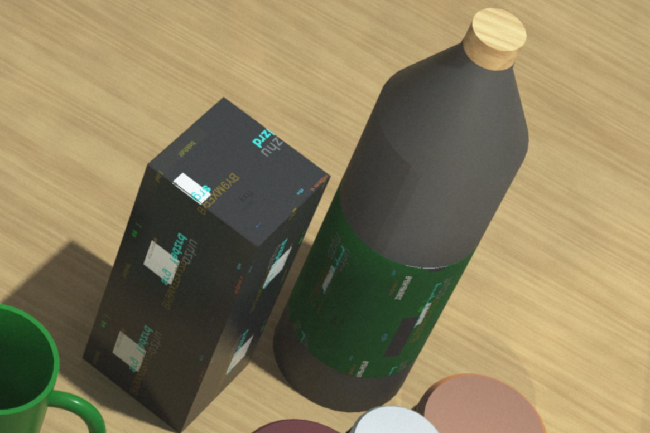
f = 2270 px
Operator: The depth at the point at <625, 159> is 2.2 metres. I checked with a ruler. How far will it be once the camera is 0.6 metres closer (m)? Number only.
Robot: 1.6
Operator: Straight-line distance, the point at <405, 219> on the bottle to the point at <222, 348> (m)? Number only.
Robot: 0.2
